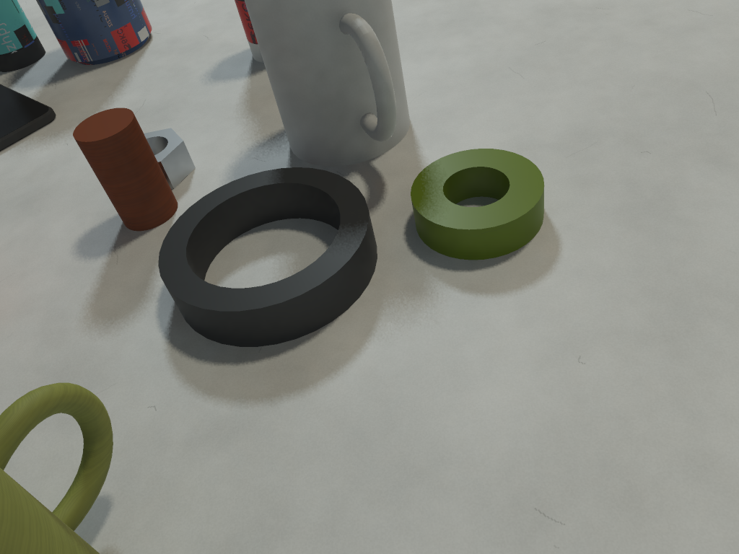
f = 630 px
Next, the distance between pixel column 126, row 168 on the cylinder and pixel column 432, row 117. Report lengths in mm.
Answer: Roughly 182 mm.
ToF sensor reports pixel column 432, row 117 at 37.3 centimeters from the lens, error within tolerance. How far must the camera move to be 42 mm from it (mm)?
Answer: 331 mm.
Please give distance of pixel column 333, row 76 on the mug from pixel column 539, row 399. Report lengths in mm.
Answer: Roughly 188 mm.
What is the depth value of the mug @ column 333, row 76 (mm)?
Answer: Roughly 317 mm.
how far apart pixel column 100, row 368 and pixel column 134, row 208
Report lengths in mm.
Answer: Roughly 96 mm.
